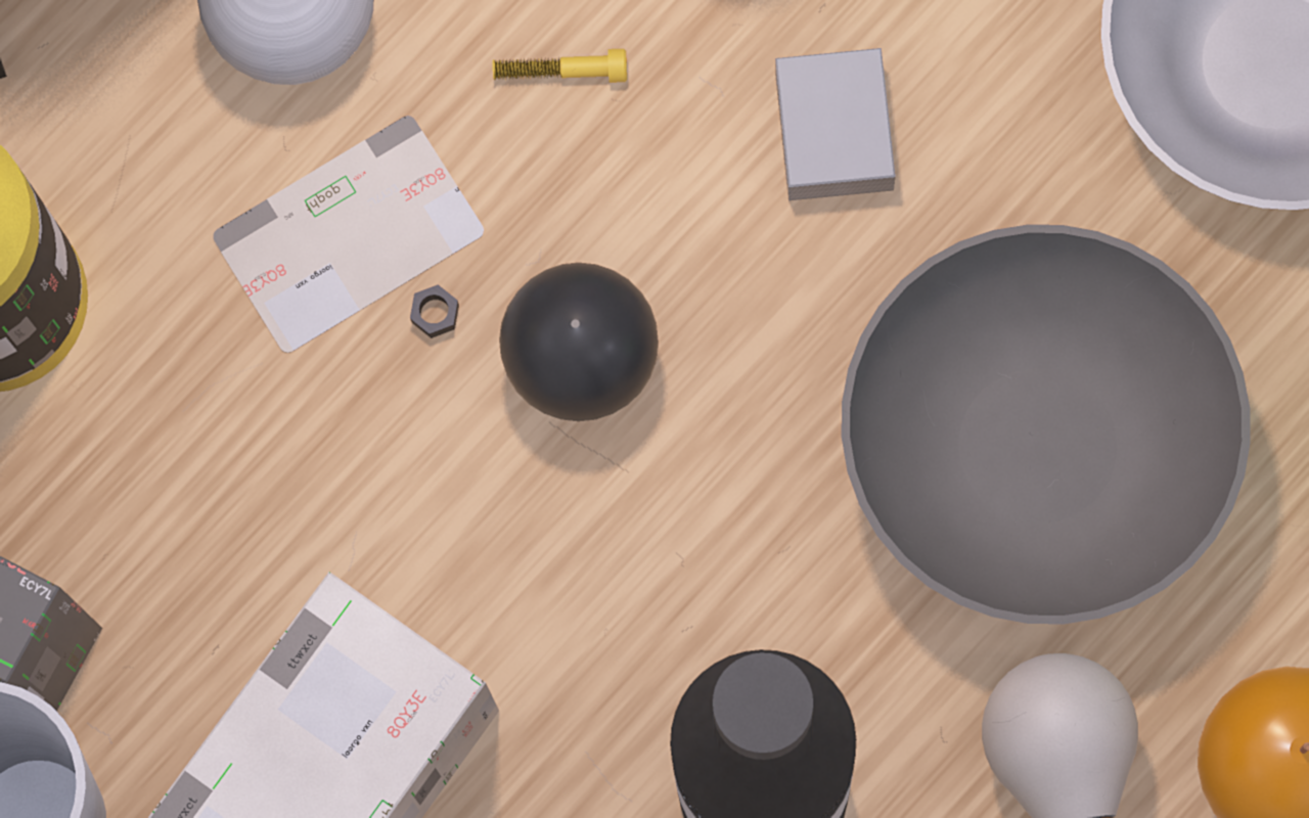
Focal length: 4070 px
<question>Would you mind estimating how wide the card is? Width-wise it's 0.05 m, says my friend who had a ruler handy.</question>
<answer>0.05 m.</answer>
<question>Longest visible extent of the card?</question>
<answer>0.08 m.</answer>
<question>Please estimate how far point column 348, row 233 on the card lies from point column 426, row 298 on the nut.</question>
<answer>0.04 m.</answer>
